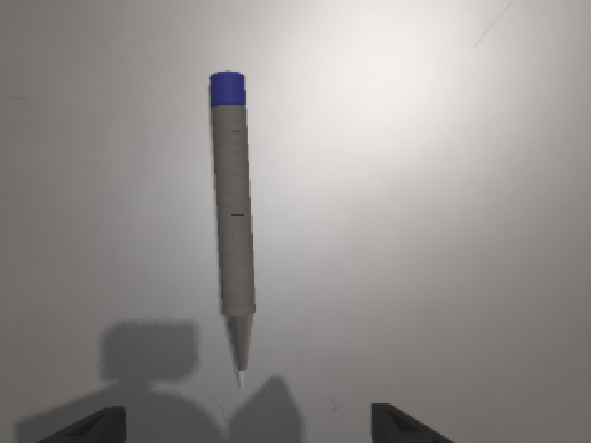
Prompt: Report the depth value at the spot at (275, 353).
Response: approx. 24 centimetres

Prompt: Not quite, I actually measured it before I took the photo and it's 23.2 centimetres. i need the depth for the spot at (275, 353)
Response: 23.2 centimetres

